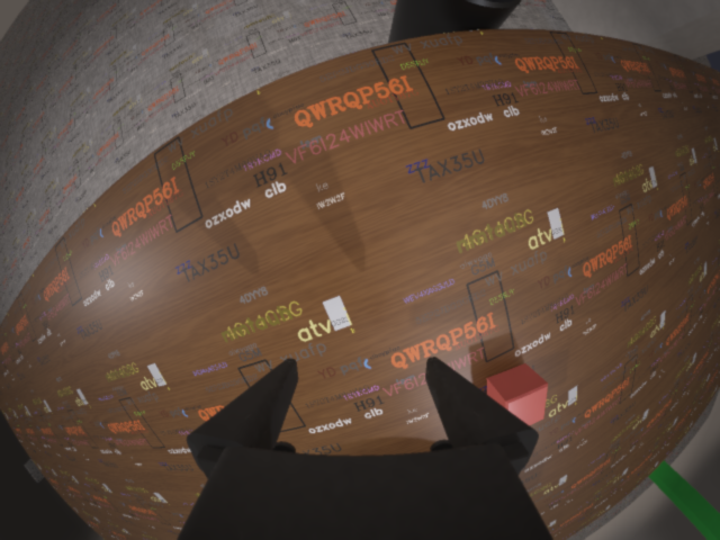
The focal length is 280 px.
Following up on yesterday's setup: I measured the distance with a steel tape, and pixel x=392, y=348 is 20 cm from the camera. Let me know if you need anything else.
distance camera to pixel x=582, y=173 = 18 cm
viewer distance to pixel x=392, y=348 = 20 cm
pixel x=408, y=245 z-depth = 19 cm
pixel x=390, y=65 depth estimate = 17 cm
